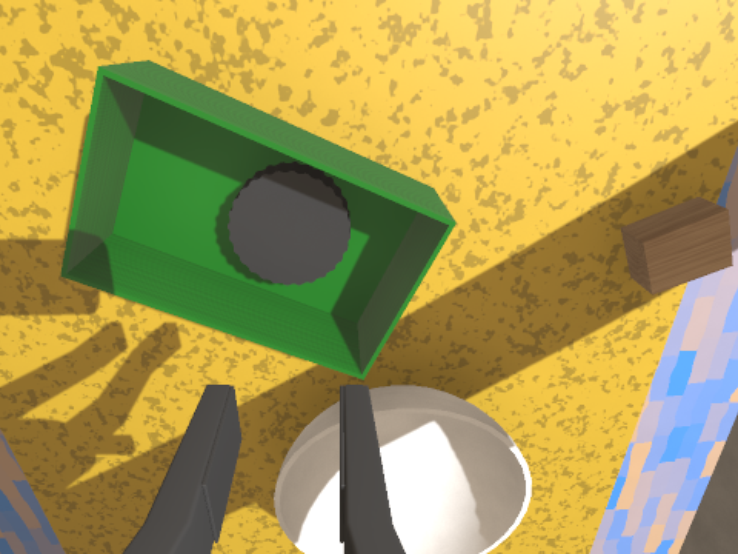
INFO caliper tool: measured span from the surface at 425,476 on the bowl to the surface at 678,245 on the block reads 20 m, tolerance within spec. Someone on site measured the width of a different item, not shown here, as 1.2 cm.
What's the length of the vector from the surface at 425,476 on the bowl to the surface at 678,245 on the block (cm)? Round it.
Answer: About 20 cm, going by the photo. Is 20 m a typo?
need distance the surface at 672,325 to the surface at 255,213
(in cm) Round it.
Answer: 23 cm.
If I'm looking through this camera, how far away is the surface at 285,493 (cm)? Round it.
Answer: 25 cm.
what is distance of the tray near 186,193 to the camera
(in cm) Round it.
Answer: 20 cm.
